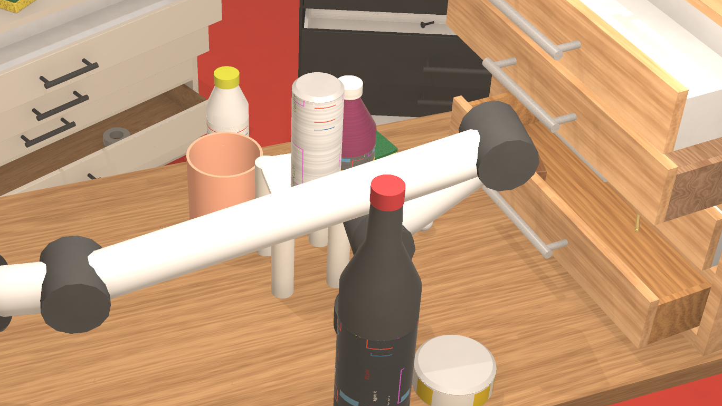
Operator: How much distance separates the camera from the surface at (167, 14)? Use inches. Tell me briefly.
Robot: Looks like 97.7 in.
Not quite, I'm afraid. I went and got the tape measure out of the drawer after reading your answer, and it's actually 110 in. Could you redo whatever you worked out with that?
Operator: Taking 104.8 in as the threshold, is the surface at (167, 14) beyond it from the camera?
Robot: Yes.
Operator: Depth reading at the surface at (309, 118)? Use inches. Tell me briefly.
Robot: 54.9 in from the camera.
